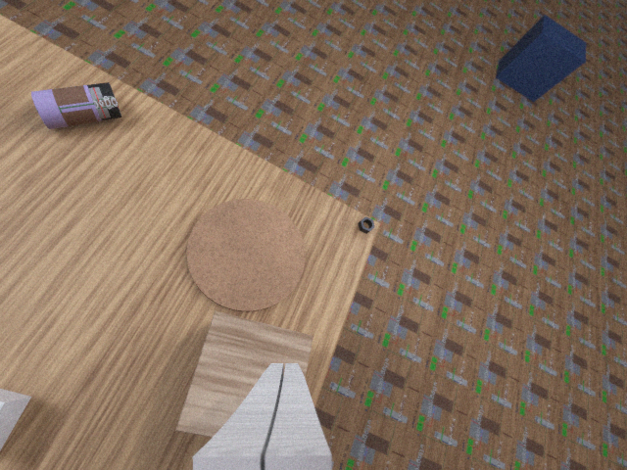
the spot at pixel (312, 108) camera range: 146 cm
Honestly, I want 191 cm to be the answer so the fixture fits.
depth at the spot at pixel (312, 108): 146 cm
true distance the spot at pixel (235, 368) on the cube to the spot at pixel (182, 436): 8 cm
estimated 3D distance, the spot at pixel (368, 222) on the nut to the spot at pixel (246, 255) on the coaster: 12 cm
